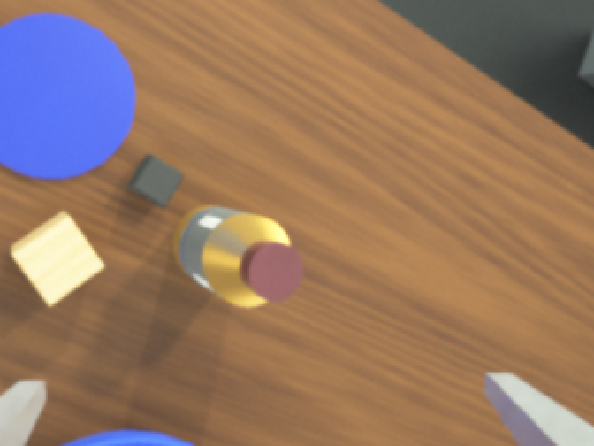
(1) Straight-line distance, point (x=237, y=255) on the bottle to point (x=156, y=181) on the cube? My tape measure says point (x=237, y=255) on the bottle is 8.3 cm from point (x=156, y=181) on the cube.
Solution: 8.3 cm
